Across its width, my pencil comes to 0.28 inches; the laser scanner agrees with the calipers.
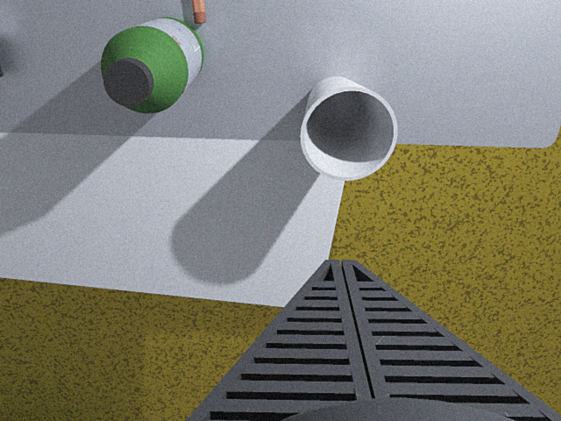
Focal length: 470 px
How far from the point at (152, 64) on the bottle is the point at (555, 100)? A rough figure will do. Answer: 15 inches
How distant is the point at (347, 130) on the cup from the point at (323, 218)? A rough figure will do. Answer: 4 inches
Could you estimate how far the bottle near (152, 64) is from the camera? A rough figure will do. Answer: 13 inches
